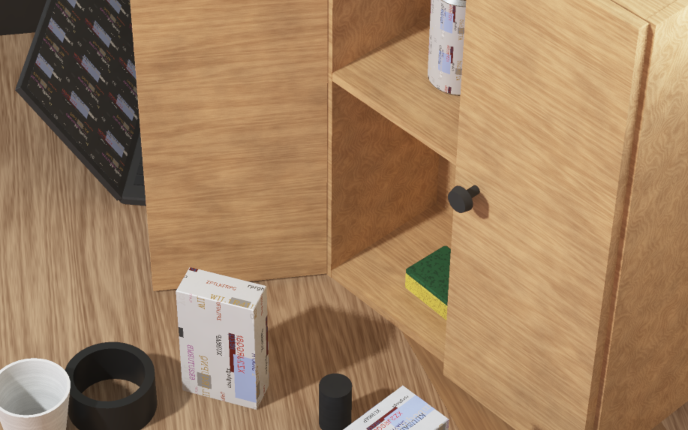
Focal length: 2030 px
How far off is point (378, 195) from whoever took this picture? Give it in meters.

2.31 m

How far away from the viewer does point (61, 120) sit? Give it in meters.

2.36 m

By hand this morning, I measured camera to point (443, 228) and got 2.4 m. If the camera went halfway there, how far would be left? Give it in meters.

1.2 m

